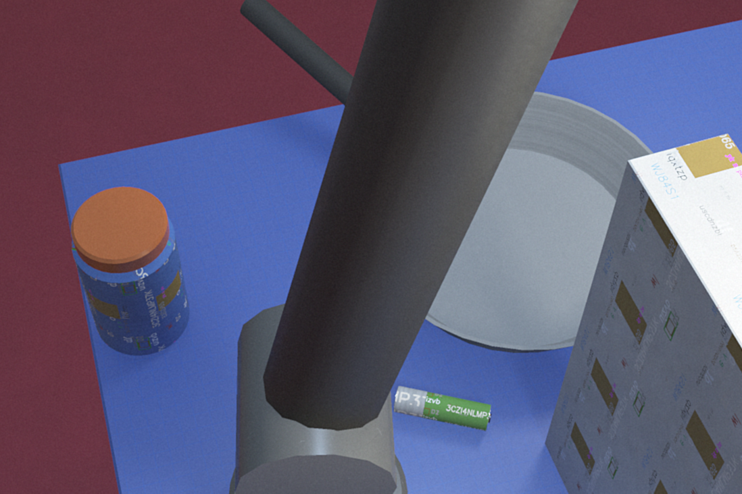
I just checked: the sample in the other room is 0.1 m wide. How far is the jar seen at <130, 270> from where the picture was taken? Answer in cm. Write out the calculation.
Actual size: about 6.5 cm
Opposite edges: (82, 283), (179, 259)
Apparent size = sqrt((179 - 82)^2 + (283 - 259)^2) = 100 px
Focal length: about 1210 px
Depth = focal length * actual size / apparent size = 1210 * 6.5 / 100 = 78.7 cm
